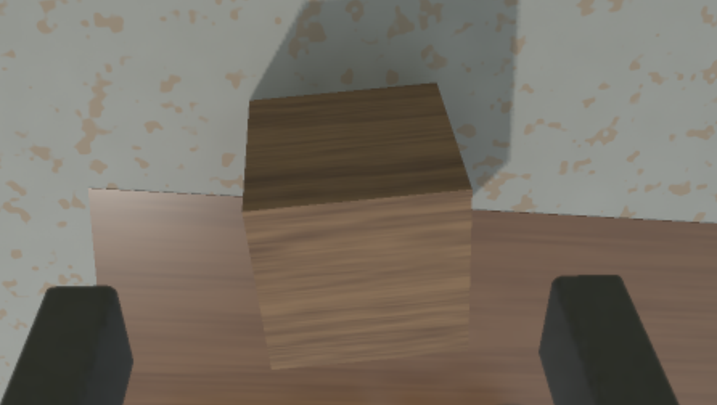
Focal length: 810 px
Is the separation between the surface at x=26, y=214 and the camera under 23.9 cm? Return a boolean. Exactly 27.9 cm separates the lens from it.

False

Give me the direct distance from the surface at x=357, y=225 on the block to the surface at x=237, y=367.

It comes to 13.9 cm.

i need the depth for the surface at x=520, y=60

The camera is 25.9 cm from the surface at x=520, y=60.

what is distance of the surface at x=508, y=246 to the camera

30.4 cm from the camera.

